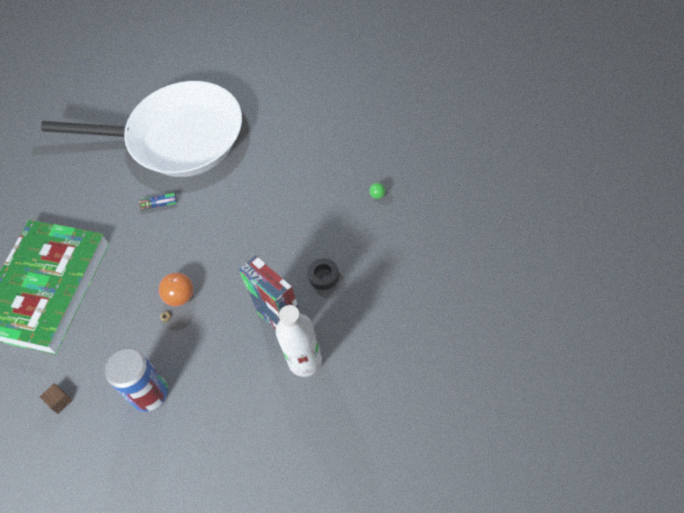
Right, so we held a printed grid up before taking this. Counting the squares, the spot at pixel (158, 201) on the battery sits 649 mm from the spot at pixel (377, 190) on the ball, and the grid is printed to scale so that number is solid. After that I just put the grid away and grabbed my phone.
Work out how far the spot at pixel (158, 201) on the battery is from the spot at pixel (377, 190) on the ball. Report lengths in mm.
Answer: 649
